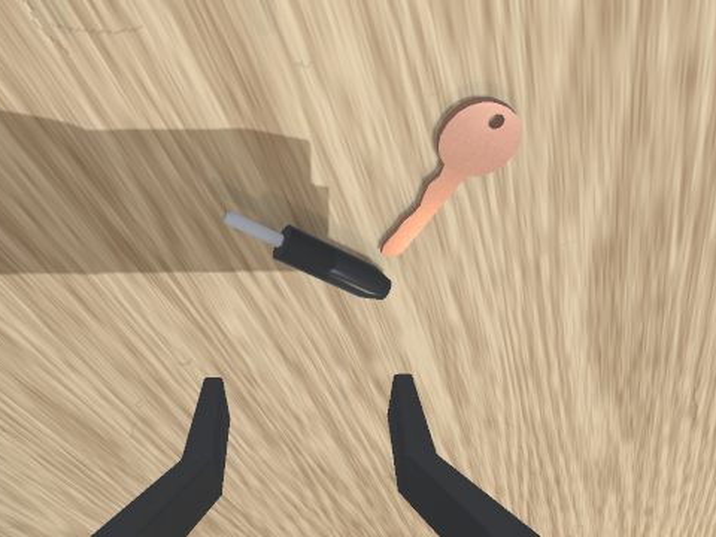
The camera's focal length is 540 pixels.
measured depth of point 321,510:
27.9 centimeters
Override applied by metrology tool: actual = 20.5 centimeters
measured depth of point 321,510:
20.5 centimeters
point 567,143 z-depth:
10.8 centimeters
